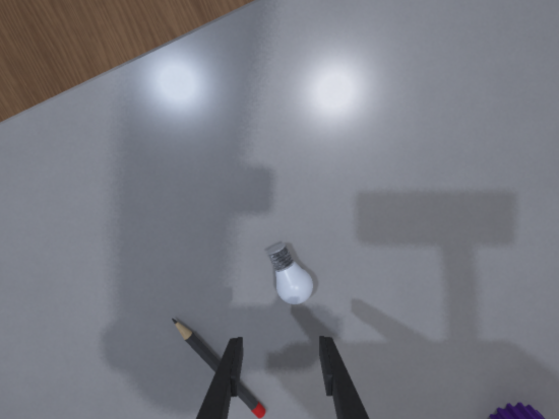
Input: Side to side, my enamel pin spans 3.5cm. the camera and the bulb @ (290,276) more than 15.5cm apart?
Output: Yes.
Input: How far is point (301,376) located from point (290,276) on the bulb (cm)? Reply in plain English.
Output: Close to 8.2cm.
